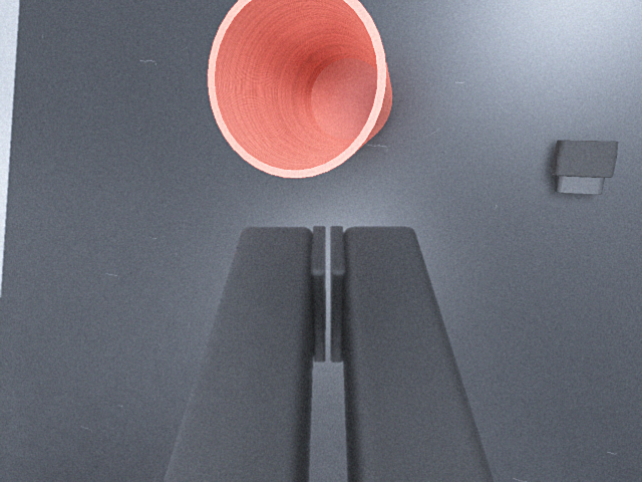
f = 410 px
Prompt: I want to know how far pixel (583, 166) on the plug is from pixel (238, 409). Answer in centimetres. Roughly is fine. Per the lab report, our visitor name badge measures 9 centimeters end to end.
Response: 21 centimeters.

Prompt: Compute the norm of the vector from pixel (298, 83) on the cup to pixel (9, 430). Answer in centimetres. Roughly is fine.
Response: 45 centimeters.

